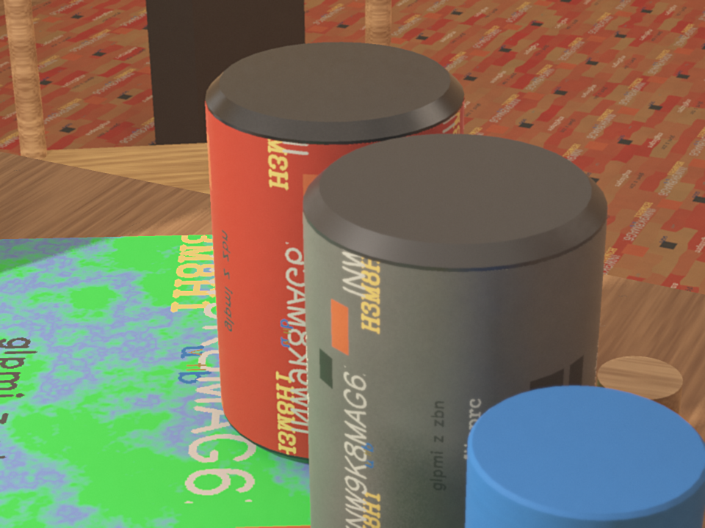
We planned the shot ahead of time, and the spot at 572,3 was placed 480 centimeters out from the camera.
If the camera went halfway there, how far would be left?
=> 240 centimeters
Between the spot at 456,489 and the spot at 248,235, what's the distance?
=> Approx. 13.3 centimeters
